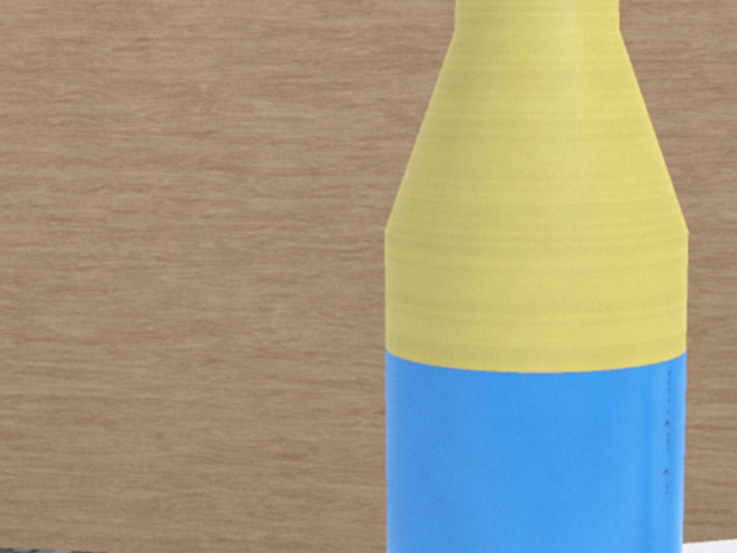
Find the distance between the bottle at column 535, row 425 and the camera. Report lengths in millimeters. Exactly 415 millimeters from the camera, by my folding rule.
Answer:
415 millimeters.
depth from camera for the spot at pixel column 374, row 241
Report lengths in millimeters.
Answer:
3881 millimeters.
